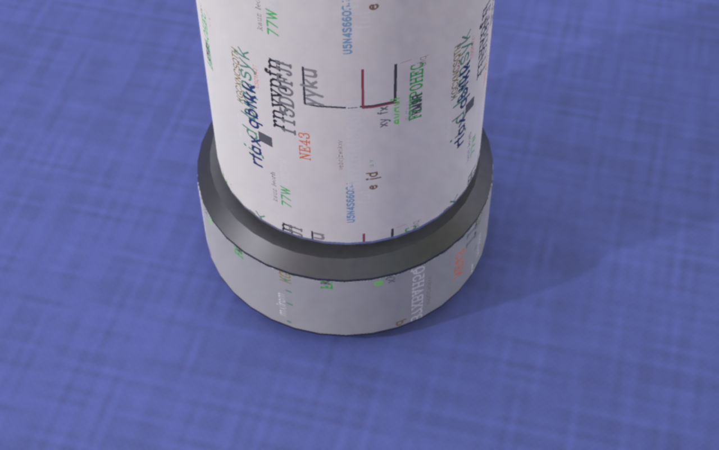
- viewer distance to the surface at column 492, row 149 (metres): 0.421
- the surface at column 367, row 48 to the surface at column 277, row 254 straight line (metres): 0.08
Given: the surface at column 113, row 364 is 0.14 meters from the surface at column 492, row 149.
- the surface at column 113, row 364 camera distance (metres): 0.374
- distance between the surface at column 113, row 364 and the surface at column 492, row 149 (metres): 0.14
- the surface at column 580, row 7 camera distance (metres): 0.467
